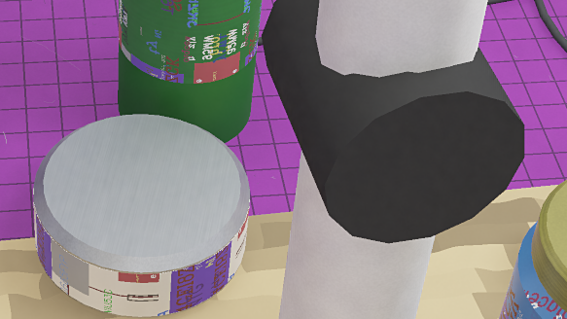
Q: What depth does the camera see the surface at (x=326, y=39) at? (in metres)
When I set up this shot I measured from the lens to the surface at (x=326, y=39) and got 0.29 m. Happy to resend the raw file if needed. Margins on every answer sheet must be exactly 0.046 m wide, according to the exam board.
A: 0.29 meters.
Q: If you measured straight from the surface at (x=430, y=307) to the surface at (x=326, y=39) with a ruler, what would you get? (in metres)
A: 0.173 meters.
